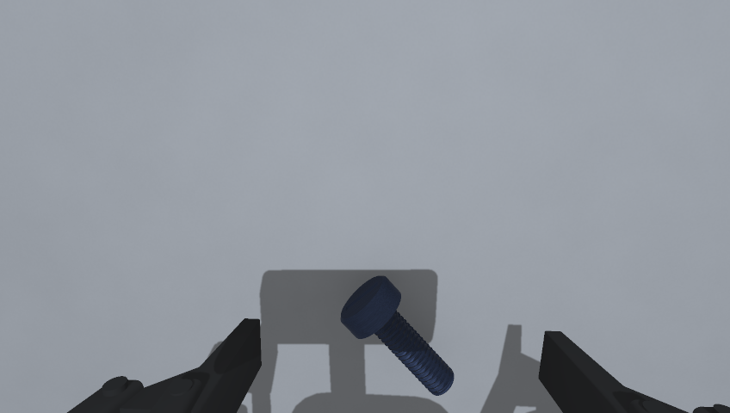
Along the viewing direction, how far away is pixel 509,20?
10.7 cm
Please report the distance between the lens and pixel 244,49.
11.2 cm
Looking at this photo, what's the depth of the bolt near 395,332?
11.3 cm
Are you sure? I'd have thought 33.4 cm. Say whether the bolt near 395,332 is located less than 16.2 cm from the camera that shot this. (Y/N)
Y
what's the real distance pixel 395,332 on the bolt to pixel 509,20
11.4 cm
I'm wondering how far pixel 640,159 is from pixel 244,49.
14.6 cm
